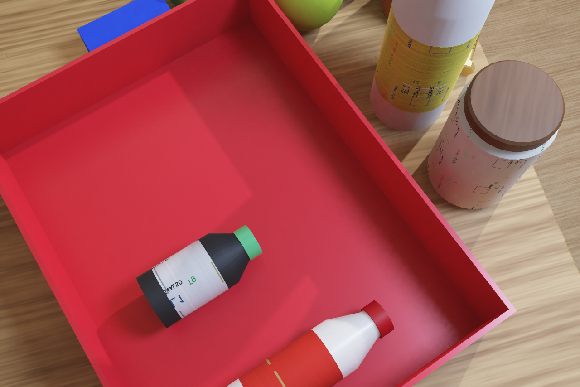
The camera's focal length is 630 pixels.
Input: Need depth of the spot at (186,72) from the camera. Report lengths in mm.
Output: 661
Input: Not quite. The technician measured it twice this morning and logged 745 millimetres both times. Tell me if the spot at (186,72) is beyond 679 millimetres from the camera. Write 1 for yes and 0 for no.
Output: 1
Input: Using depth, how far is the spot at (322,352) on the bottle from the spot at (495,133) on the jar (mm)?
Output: 247
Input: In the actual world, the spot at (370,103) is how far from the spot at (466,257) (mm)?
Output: 232
